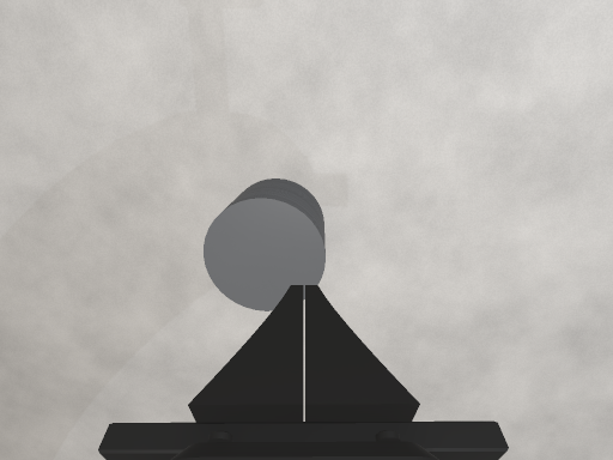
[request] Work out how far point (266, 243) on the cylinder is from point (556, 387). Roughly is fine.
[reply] 22 cm
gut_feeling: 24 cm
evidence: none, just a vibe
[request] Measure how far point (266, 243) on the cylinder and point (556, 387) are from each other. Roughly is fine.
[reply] 22 cm
